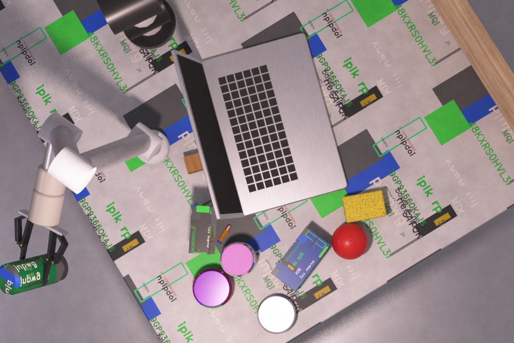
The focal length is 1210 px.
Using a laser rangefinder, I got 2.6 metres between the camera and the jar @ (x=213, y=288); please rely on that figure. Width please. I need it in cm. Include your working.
Depth ≈ 260.0 cm (as stated)
Endpoints: (195, 297), (232, 278)
Size in the image = √((232 − 195)² + (297 − 278)²) = 42 px
Physical size = depth × size in the image ÷ focal length = 260.0 × 42 ÷ 1210 = 9.0 cm
